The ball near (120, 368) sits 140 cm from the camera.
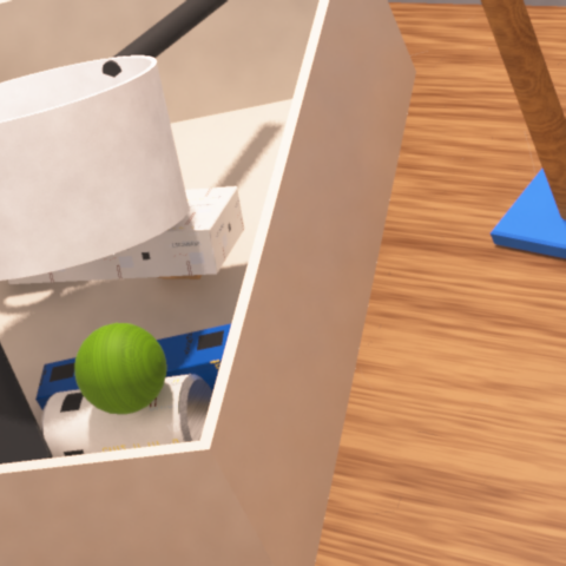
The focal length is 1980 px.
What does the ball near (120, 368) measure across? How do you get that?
Depth ≈ 140.0 cm (your figure)
Endpoints: (88, 336), (152, 400)
Size in the image = √((152 - 88)² + (400 - 336)²) = 91 px
True size = depth × size in the image / focal length = 140.0 × 91 / 1980 = 6.4 cm
